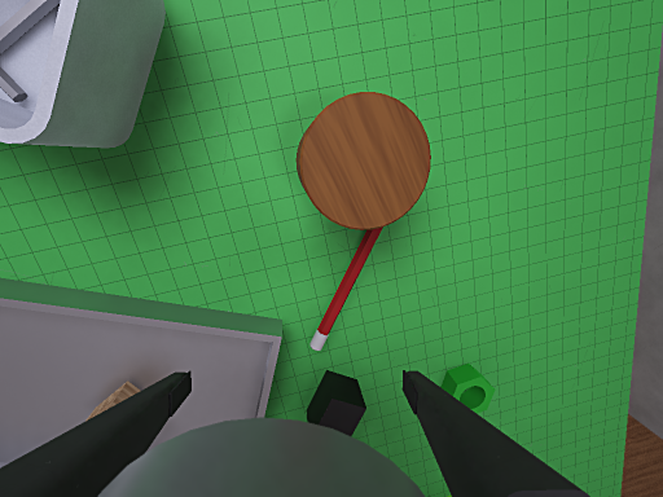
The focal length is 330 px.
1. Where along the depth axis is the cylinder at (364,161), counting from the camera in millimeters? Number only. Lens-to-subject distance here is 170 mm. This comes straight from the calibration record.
170
